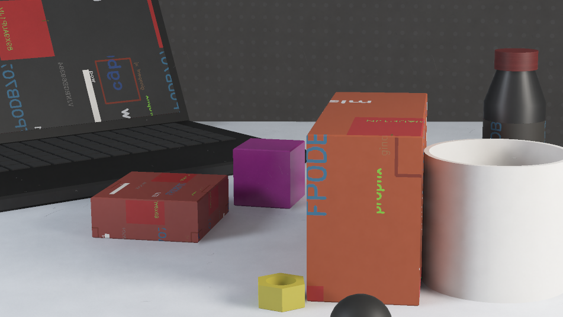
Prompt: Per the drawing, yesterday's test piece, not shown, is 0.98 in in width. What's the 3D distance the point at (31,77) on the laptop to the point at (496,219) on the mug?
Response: 23.5 in.

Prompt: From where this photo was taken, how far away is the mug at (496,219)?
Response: 24.8 in.

